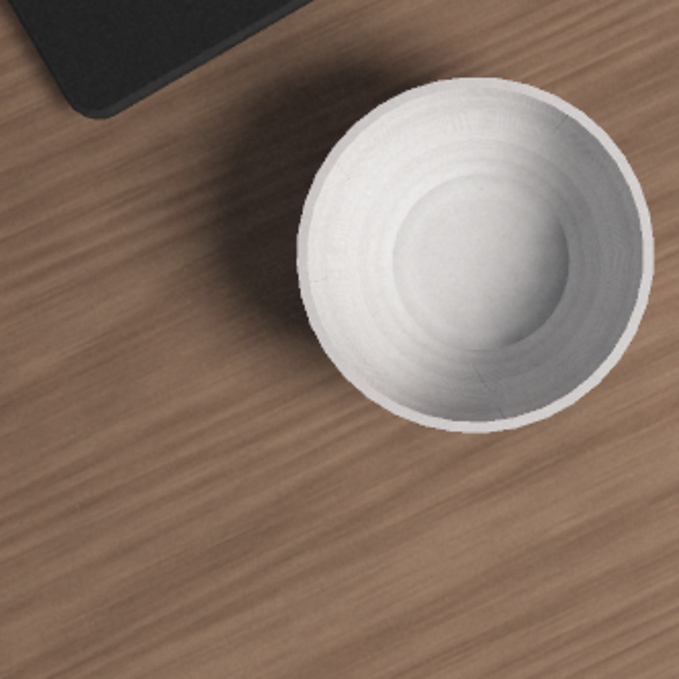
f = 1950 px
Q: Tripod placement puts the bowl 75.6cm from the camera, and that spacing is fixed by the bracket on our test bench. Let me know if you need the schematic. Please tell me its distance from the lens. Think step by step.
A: Depth ≈ 75.6 cm (as stated)
No estimate is needed, so the answer is 75.6 cm.
